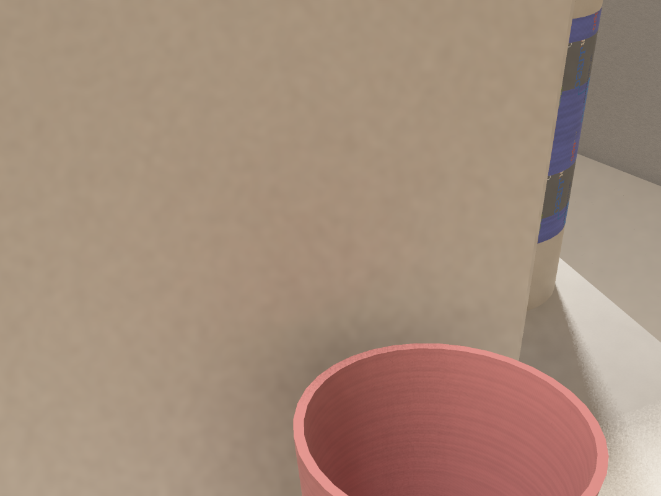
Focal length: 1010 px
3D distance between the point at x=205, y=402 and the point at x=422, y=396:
0.07 m.
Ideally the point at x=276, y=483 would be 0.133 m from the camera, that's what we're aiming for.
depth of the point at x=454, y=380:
0.326 m.
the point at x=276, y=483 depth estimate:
0.353 m.
